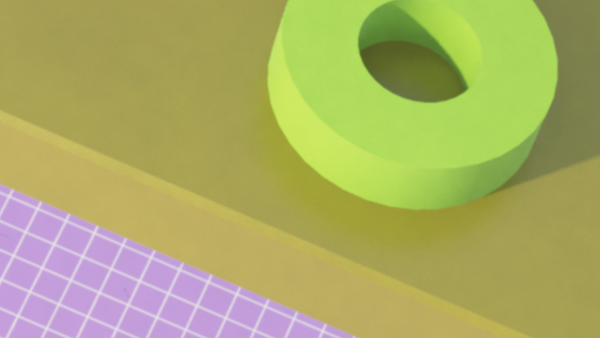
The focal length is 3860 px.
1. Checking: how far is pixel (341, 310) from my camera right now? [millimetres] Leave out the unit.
967
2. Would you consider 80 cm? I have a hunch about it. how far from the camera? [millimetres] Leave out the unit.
967
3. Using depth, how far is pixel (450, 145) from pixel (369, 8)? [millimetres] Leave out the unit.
44
